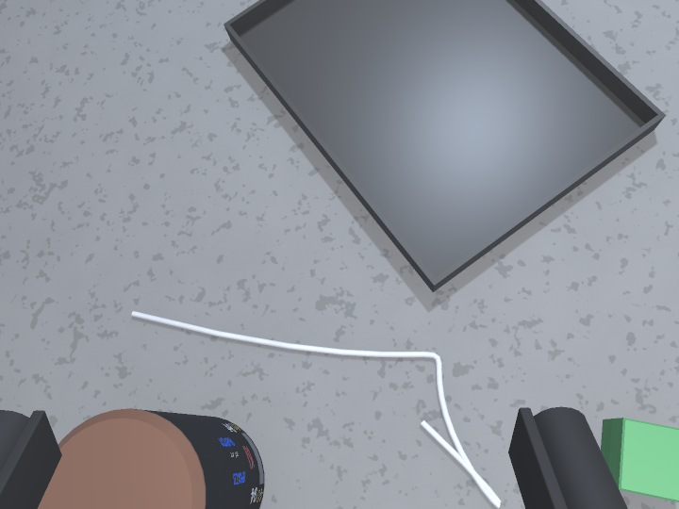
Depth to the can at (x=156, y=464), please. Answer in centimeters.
It's roughly 23.9 centimetres from the lens.

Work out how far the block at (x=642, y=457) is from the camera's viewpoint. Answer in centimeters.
Close to 28.7 centimetres.

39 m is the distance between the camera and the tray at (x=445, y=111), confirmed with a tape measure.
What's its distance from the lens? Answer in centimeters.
I think there's been a mix-up: it looks like 39 centimetres, not 39 m.

